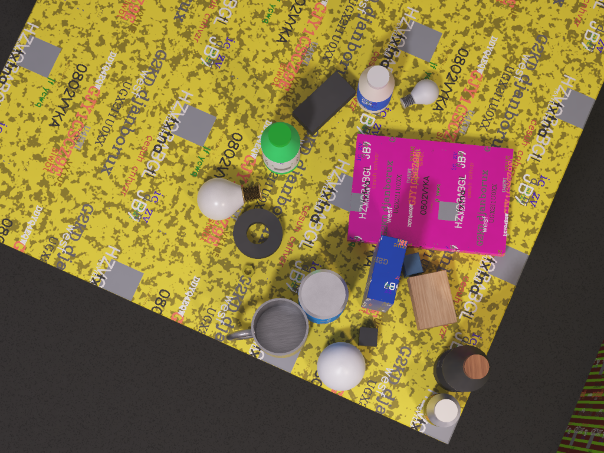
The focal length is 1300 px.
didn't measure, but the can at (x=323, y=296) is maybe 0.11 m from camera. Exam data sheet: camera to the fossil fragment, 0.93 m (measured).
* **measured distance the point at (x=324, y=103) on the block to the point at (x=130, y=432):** 1.12 m
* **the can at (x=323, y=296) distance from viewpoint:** 1.7 m
